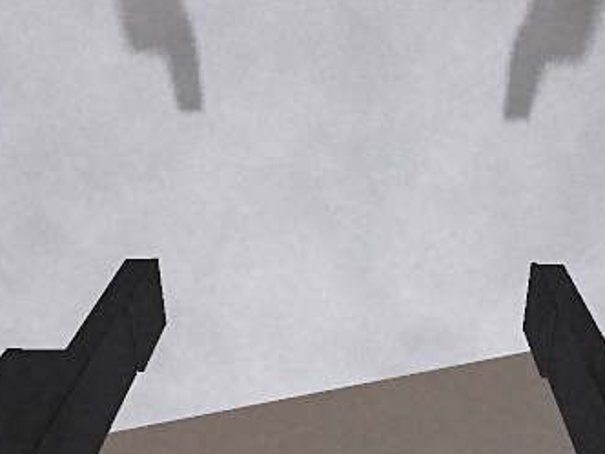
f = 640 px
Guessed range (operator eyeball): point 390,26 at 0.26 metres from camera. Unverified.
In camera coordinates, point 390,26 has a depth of 0.214 metres.
